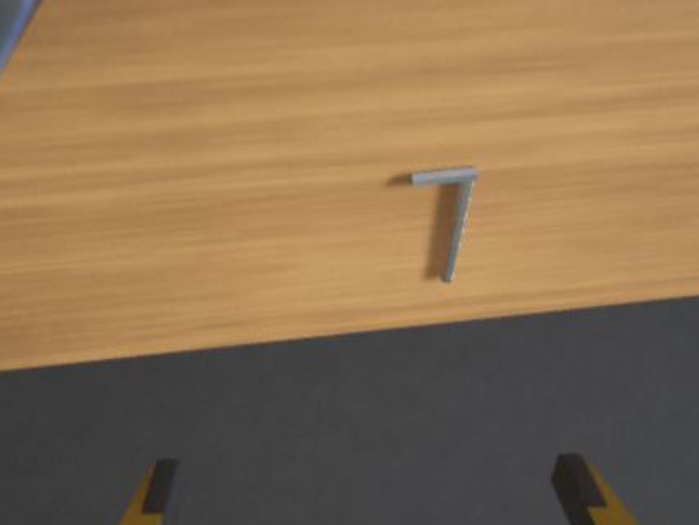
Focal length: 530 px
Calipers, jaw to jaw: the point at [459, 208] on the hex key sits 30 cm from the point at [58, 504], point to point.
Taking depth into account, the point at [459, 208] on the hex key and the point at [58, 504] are 30 cm apart.
